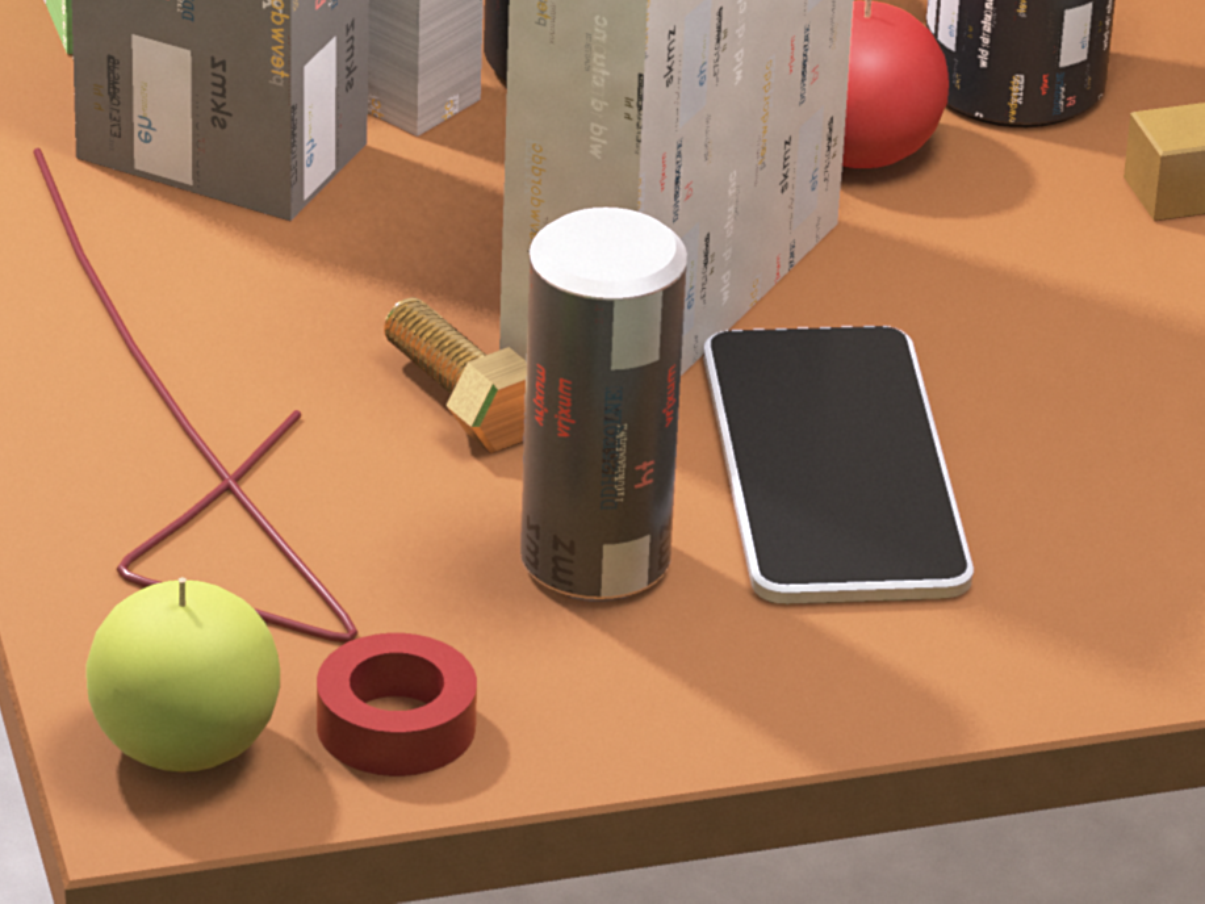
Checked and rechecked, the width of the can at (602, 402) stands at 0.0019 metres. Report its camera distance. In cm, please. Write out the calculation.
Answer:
0.0019 metres can't be right, so I'll go by the picture.
Real size: about 5.2 cm
Edges: (526, 401), (678, 407)
Size in pixels = sqrt((678 - 526)^2 + (407 - 401)^2) = 152 px
Focal length: about 5280 px
Depth = focal length * real size / size in pixels = 5280 * 5.2 / 152 = 180.6 cm
